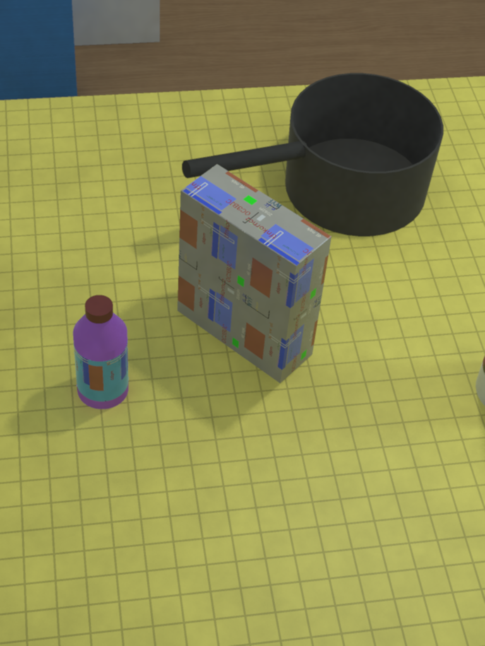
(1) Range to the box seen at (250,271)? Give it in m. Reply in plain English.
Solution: 1.33 meters from the camera.
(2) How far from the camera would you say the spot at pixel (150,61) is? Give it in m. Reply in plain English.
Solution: About 2.93 meters.
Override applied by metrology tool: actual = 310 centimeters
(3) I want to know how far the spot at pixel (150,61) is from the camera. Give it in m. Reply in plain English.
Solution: From what you told me, 3.1 meters.
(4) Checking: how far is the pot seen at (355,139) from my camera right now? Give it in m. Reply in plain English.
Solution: Depth: 1.81 meters.
